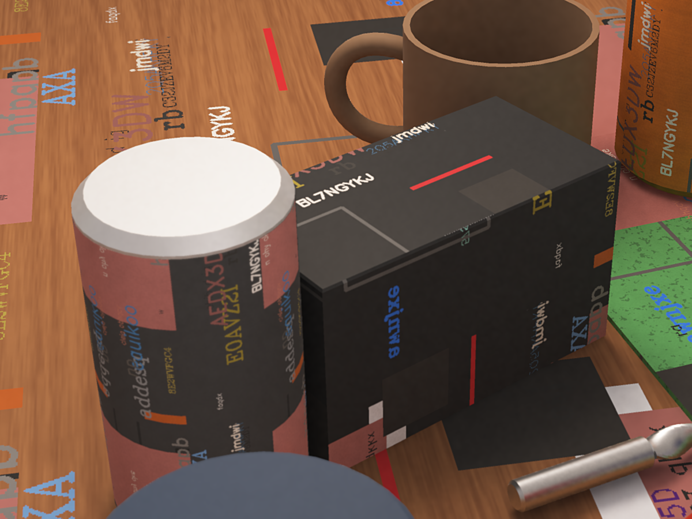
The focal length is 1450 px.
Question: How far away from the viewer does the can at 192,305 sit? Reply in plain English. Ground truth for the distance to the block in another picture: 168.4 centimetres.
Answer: The can at 192,305 sits 41 centimetres from the camera.

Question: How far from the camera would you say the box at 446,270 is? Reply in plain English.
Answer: The camera sees the box at 446,270 at a depth of 48.7 centimetres.

